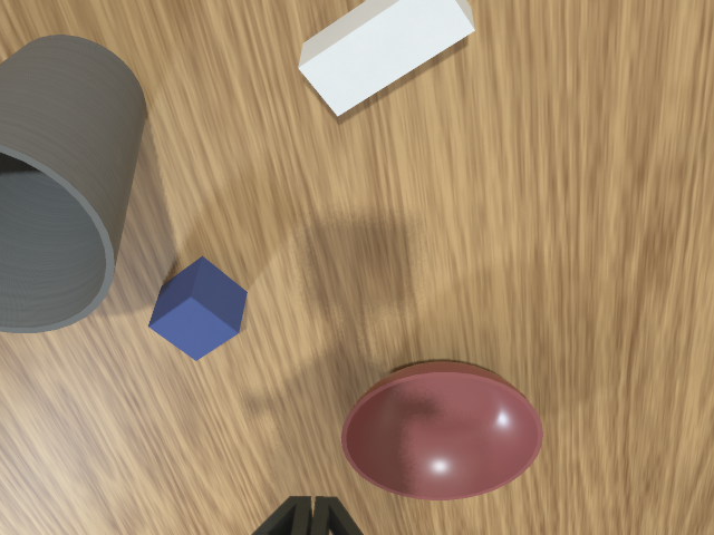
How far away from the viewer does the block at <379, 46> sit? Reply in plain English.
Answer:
The depth of the block at <379, 46> is 33.1 centimeters.
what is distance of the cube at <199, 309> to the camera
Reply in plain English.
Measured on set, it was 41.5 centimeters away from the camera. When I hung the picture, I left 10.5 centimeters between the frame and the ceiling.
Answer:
The scene depth at the cube at <199, 309> is 41.5 centimeters.
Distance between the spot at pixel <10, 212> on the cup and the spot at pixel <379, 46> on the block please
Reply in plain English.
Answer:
The Euclidean distance from the spot at pixel <10, 212> on the cup to the spot at pixel <379, 46> on the block measures 17.3 centimeters.
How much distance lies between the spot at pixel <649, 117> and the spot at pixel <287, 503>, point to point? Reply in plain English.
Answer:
Straight-line distance, the spot at pixel <649, 117> to the spot at pixel <287, 503>: 30.7 centimeters.
